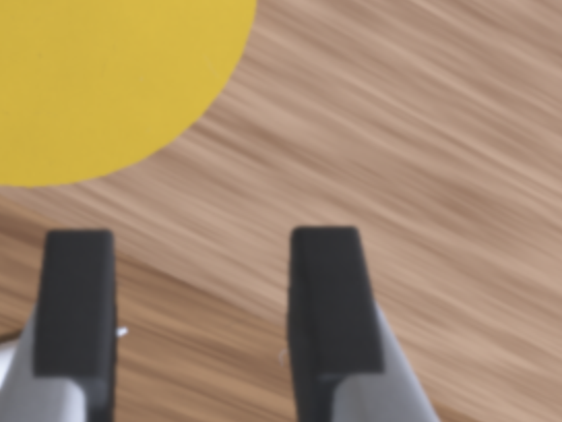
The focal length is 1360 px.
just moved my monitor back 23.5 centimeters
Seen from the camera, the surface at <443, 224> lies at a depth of 28.5 centimeters.
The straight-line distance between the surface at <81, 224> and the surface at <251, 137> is 4 centimeters.
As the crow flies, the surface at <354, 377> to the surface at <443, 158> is 15.6 centimeters.
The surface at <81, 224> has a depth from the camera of 27.8 centimeters.
